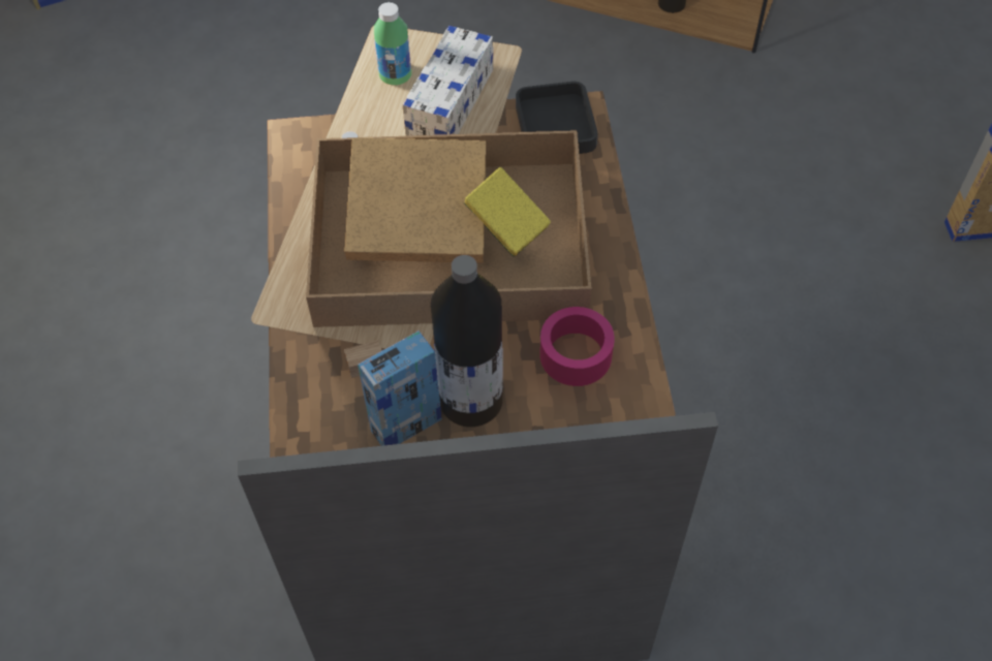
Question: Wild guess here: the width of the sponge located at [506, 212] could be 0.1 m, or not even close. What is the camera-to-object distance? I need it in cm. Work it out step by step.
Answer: Physical size ~ 7.4 cm
Endpoints: (488, 229), (525, 195)
Apparent size = sqrt((525 - 488)**2 + (229 - 195)**2) = 50 px
Focal length ~ 1190 px
Distance from the camera = focal length * physical size / apparent size = 1190 * 7.4 / 50 = 176.1 cm
